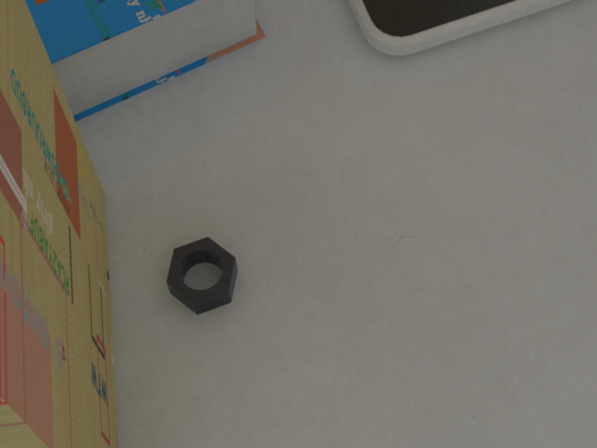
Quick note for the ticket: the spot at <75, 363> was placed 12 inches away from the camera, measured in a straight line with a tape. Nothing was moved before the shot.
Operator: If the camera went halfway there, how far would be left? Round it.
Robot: 6 inches
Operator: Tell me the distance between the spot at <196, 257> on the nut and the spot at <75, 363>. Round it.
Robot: 3 inches
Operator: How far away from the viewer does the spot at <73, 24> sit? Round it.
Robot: 15 inches
